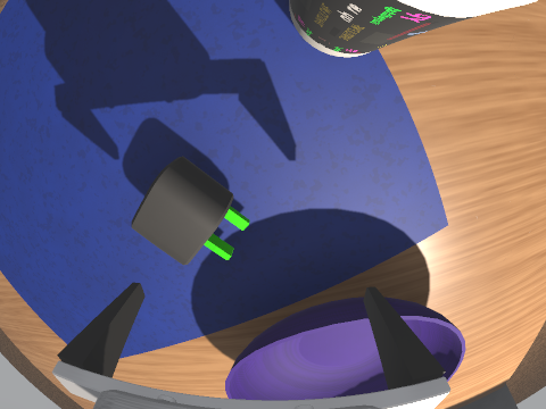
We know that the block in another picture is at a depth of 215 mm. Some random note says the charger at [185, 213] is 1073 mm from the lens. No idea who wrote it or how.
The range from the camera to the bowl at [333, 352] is 210 mm.
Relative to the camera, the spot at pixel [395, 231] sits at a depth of 162 mm.
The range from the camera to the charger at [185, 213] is 121 mm.
